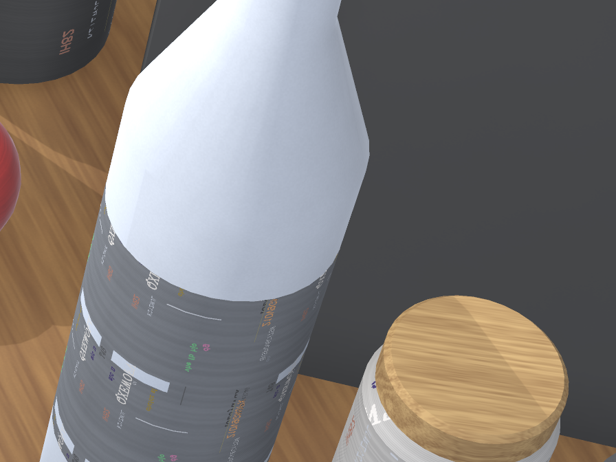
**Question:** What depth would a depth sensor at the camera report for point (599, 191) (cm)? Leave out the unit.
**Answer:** 94.3

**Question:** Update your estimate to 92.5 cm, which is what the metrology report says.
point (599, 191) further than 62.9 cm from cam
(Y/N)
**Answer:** Y.

